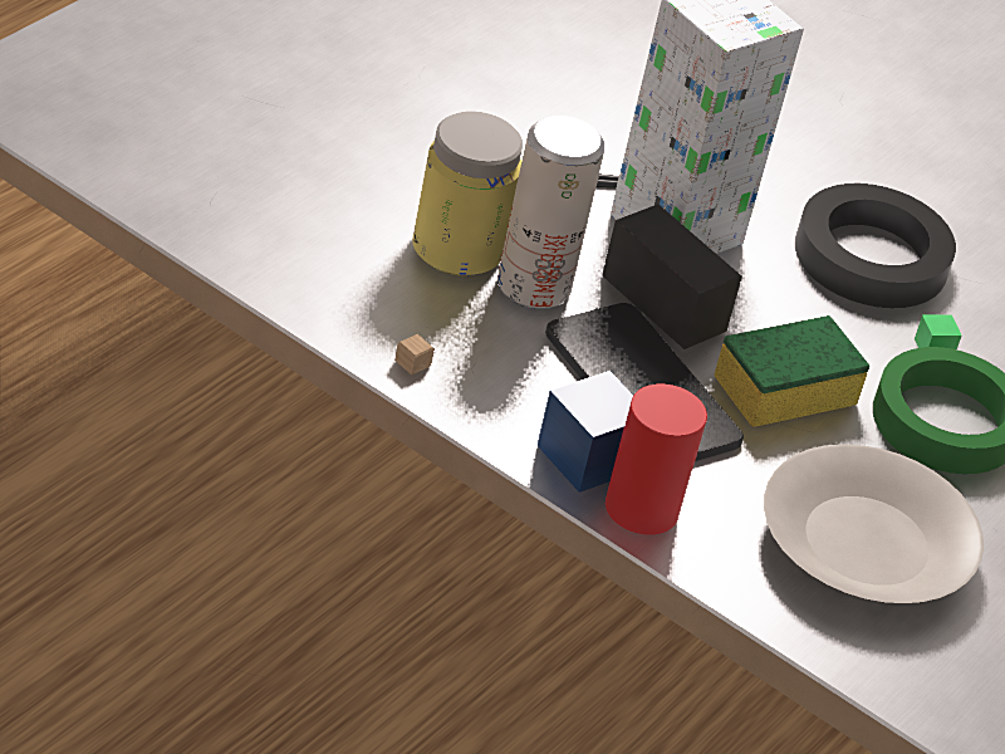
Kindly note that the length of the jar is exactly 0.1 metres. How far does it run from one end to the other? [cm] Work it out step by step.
Actual span = 10.0 cm (your figure)
No estimate is needed, so the answer is 10.0 cm.
